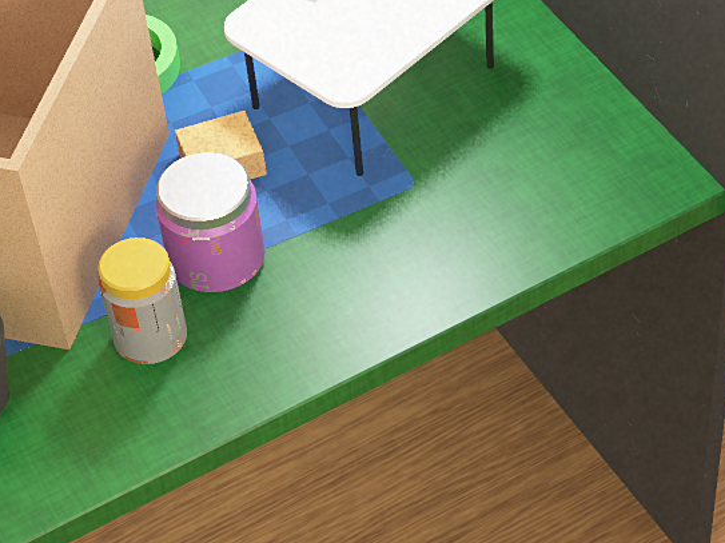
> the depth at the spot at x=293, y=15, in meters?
1.85 m.
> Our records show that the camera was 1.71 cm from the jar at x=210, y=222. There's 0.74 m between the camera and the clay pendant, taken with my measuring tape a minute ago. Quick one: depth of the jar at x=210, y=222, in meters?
About 1.71 m, going by the photo. Is 1.71 cm a typo?
